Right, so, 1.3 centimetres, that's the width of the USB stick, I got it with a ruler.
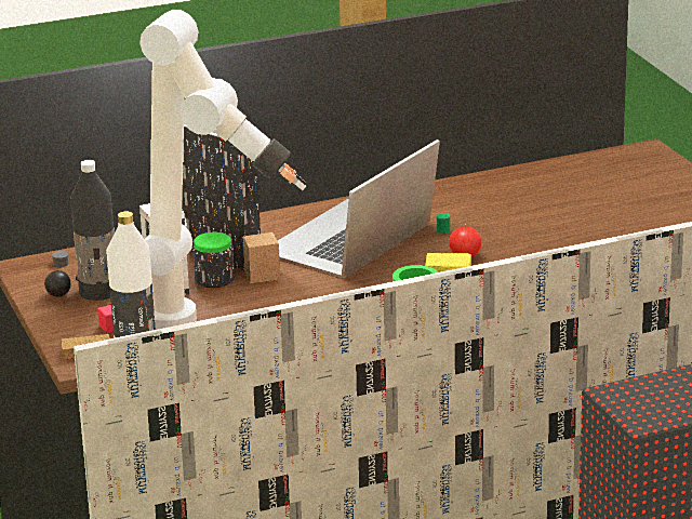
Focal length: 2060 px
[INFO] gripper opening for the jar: 9 centimetres.
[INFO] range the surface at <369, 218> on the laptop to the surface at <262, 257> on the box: 25 centimetres.
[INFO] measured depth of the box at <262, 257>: 458 centimetres.
